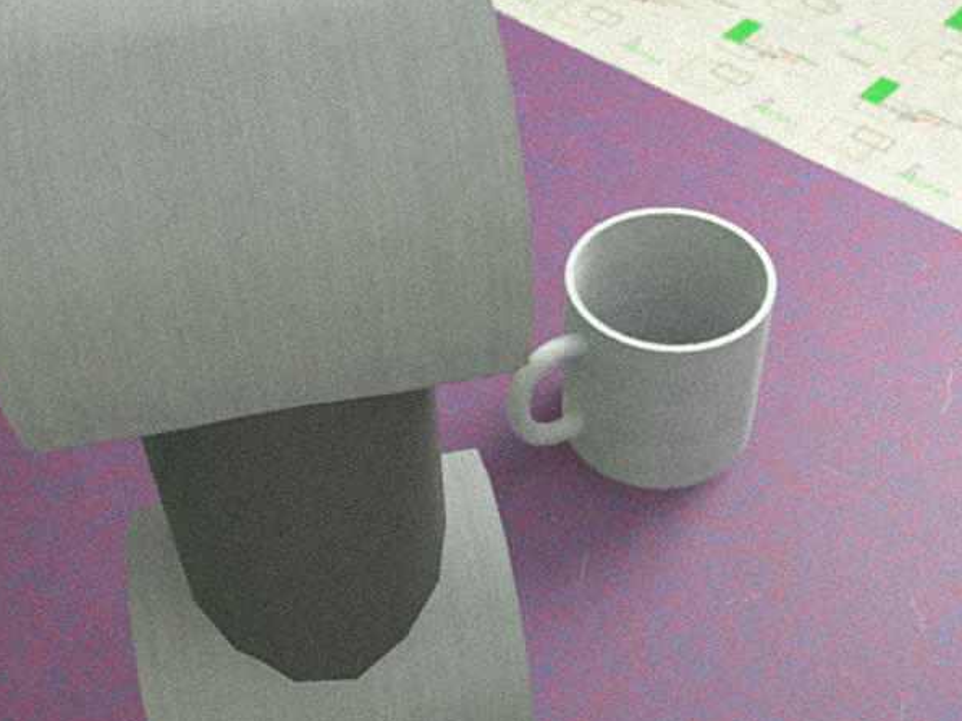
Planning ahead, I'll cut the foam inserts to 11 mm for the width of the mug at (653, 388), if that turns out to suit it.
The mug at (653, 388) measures 95 mm across.
